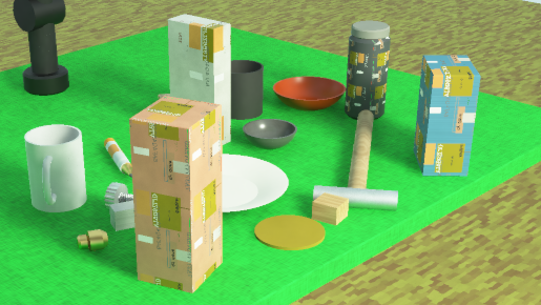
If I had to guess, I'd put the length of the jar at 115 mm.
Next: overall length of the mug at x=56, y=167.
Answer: Probably 121 mm.
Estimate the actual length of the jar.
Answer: My estimate is 138 mm.
